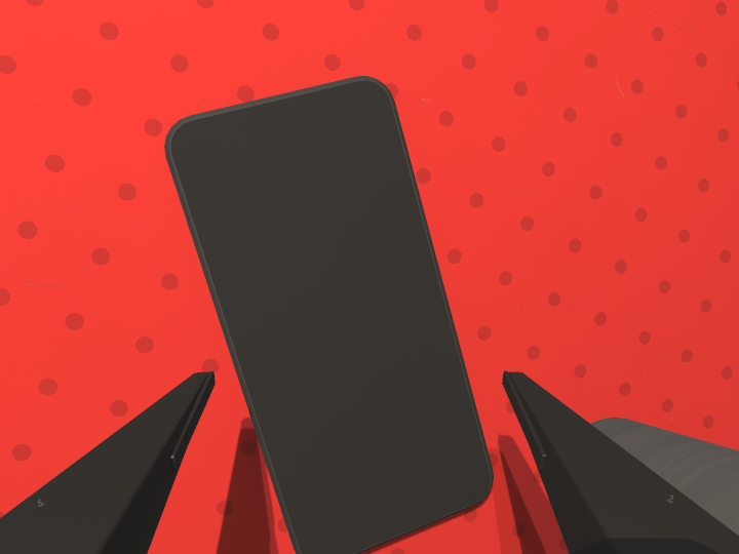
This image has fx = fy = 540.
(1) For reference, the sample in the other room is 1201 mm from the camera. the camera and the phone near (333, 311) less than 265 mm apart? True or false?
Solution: True
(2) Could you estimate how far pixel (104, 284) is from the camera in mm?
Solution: About 166 mm
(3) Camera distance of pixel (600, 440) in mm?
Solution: About 112 mm
